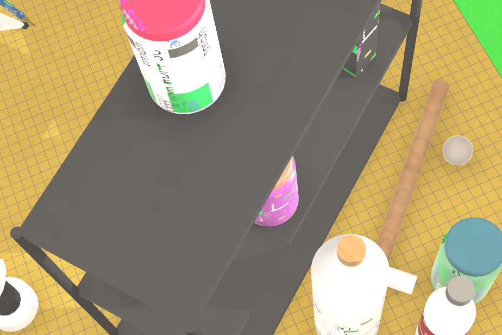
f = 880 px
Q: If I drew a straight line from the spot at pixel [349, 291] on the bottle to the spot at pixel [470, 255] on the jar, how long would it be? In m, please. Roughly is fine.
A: 0.2 m
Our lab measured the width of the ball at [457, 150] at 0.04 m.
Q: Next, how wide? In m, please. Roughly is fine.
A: 0.04 m
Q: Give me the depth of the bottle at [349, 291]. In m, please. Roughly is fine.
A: 0.93 m
